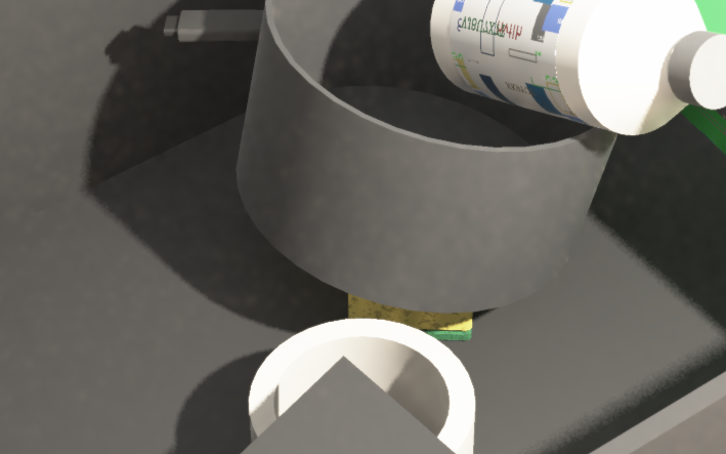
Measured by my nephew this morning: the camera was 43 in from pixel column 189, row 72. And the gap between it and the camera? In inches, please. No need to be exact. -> 43 in
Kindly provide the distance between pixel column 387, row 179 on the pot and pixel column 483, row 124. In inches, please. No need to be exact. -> About 7 in
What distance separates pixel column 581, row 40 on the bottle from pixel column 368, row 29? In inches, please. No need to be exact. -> About 8 in
